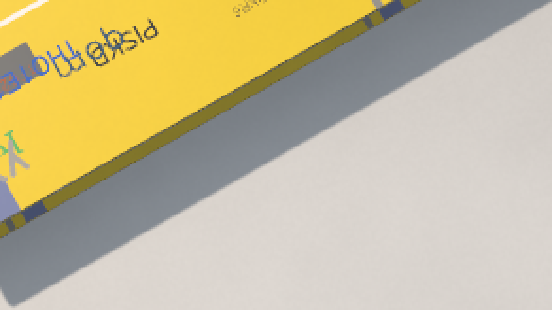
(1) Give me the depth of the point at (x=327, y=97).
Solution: About 5.1 inches
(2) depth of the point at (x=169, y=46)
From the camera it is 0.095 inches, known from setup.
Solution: About 4.6 inches, going by the photo. Is 0.095 inches a typo?
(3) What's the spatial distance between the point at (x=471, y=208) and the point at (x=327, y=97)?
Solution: About 1.2 inches
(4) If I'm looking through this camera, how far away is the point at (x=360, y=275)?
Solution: About 5 inches
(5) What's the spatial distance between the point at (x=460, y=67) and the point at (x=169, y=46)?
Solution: About 2 inches
